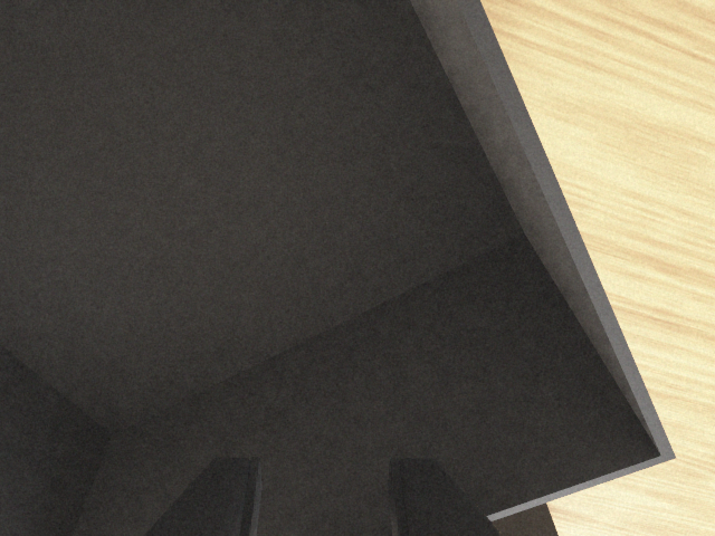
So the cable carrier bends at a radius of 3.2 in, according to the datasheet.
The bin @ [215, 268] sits 6.4 in from the camera.
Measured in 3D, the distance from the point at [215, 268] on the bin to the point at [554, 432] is 3.9 in.
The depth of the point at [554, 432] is 4.4 in.
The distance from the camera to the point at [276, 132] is 5.5 in.
